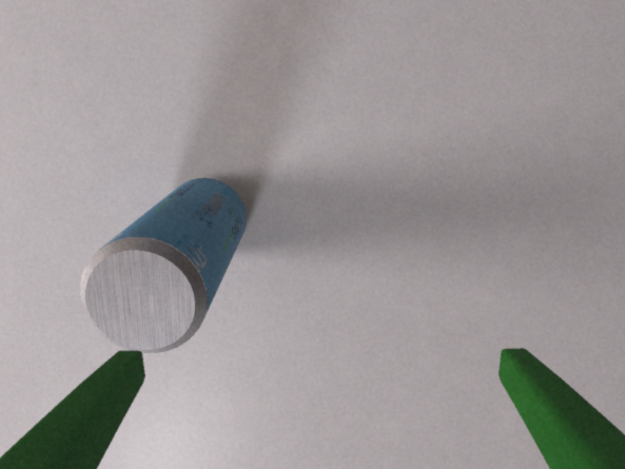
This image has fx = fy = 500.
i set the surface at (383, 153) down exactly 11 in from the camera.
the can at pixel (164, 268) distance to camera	7 in
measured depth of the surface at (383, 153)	11 in
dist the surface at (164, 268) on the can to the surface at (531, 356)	5 in
